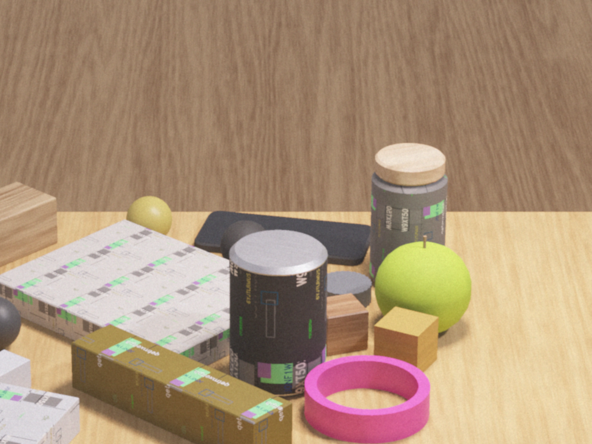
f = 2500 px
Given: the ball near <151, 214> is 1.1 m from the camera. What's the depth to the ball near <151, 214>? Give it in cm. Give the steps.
Distance from the camera = 110.0 cm (given)
So the depth is 110.0 cm.
